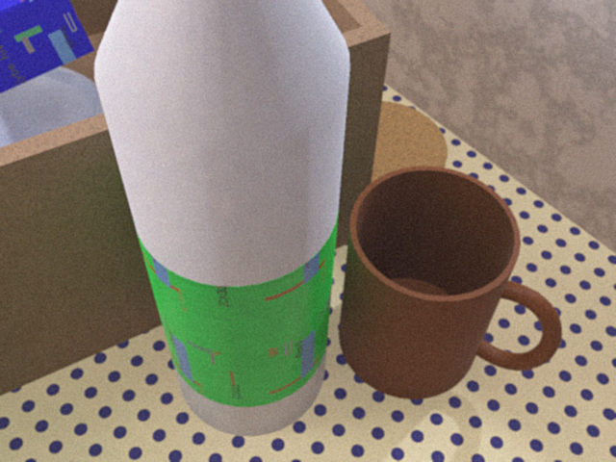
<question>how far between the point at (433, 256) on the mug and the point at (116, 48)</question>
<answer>about 0.269 m</answer>
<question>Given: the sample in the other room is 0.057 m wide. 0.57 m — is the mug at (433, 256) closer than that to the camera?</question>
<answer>yes</answer>
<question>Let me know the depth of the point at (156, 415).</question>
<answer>about 0.418 m</answer>
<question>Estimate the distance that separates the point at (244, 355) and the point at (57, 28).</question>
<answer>about 0.18 m</answer>
